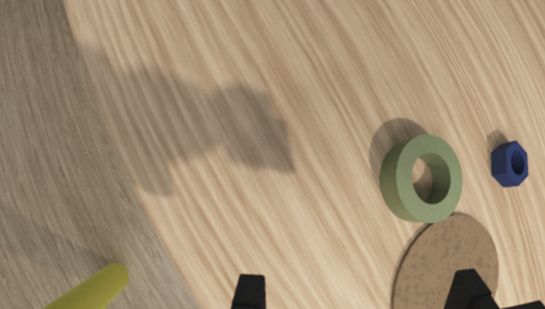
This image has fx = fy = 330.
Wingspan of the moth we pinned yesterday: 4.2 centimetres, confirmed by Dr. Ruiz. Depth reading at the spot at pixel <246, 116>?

The spot at pixel <246, 116> sits about 18.1 centimetres away.

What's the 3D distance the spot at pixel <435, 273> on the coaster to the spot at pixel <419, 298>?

Straight line: 2 centimetres.

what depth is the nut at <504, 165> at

About 20.3 centimetres.

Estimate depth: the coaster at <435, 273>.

About 18.8 centimetres.

